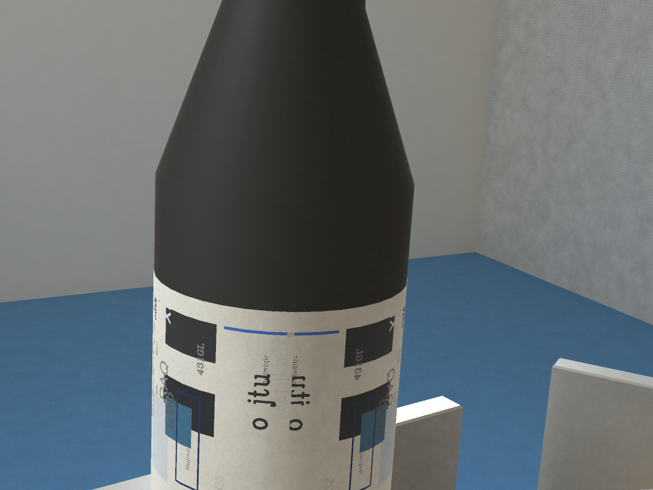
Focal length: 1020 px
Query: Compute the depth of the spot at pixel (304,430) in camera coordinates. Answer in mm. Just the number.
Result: 222
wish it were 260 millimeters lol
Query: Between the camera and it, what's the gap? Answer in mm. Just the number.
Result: 222
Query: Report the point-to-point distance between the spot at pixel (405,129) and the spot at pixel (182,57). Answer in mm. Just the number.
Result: 1067
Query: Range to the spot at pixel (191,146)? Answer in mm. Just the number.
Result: 218
